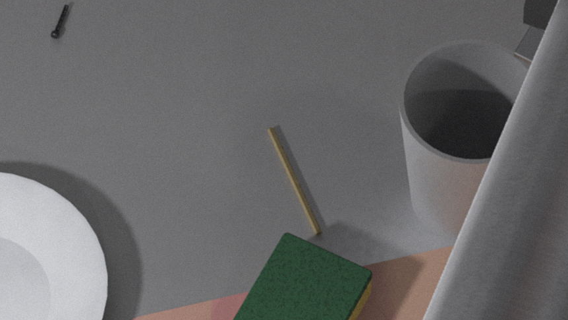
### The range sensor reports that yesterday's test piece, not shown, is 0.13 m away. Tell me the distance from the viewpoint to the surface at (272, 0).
About 1.42 m

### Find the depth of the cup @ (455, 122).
About 1.32 m

